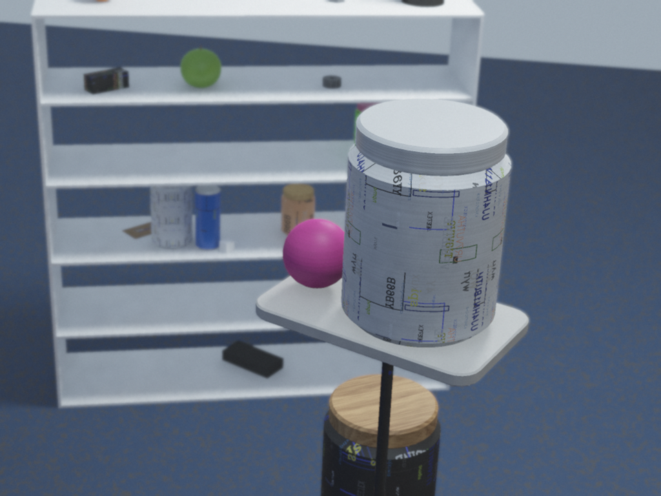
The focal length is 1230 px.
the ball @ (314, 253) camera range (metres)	0.683
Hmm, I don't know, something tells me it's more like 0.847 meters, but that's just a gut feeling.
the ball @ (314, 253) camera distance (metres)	0.683
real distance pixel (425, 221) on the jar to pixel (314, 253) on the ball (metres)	0.092
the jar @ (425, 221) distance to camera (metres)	0.613
